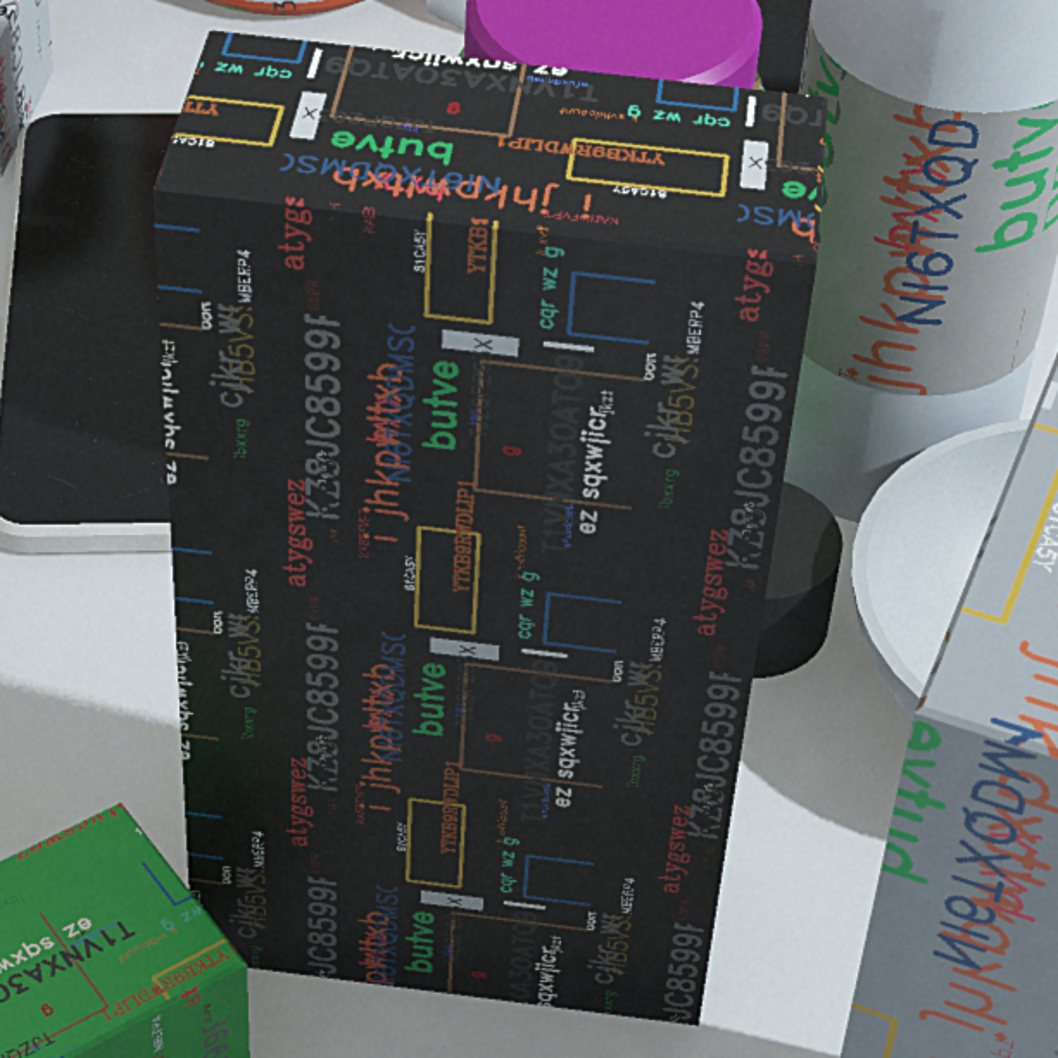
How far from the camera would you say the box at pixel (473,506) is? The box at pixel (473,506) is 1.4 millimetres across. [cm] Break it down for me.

1.4 millimetres can't be right, so I'll go by the picture.
True size: about 9.6 cm
Edge pixels: (170, 495), (770, 562)
Size in the image = sqrt((770 - 170)^2 + (562 - 495)^2) = 604 px
Focal length: about 2810 px
Depth = focal length * true size / size in the image = 2810 * 9.6 / 604 = 44.7 cm
